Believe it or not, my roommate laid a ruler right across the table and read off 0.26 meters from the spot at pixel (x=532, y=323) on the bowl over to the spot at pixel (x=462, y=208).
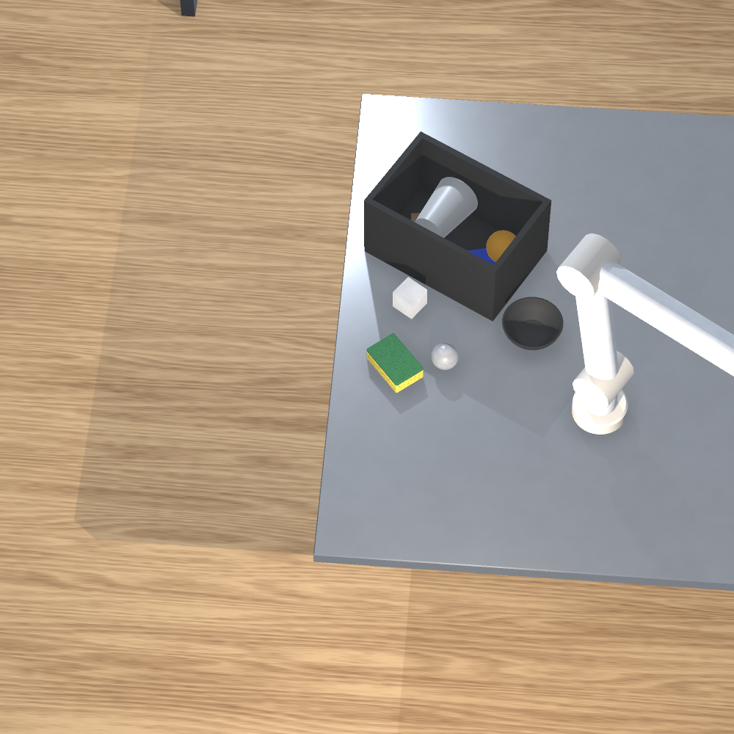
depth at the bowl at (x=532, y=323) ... 5.21 meters.
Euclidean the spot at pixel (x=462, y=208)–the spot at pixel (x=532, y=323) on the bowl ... 0.26 meters.
